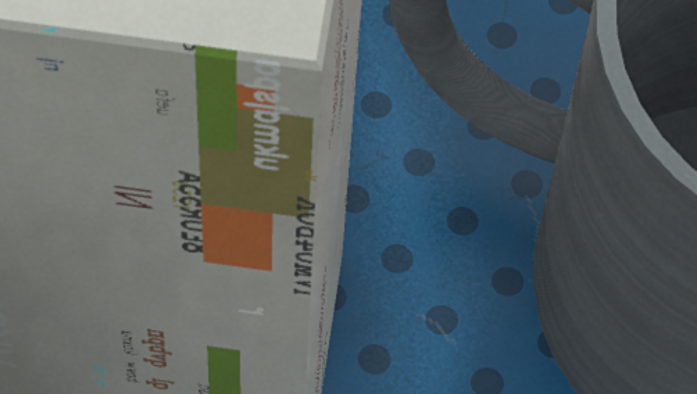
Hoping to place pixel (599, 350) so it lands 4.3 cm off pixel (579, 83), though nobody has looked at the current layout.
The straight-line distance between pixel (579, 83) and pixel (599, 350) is 5.5 cm.
